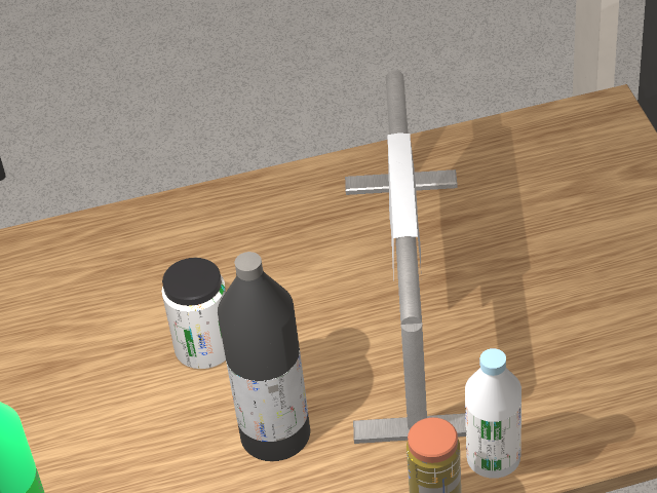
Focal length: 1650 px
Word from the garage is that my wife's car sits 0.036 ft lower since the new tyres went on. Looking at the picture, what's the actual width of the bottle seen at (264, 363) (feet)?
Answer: 0.3
